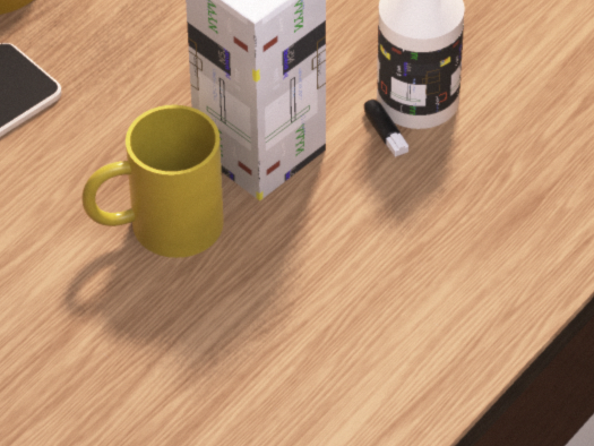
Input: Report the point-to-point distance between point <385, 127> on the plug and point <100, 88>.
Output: 0.23 m
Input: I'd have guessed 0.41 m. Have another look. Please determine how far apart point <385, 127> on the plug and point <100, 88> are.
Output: 0.23 m
